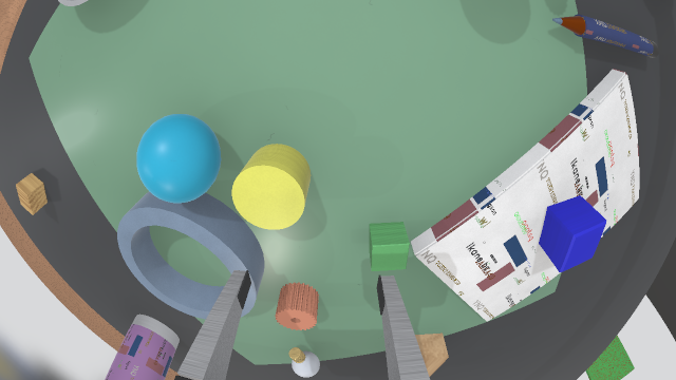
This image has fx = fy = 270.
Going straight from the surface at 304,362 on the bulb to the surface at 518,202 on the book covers 21.1 cm.
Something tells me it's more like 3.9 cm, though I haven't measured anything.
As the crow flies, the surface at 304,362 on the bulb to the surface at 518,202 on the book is 21.1 cm.
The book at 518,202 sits 12.2 cm from the camera.
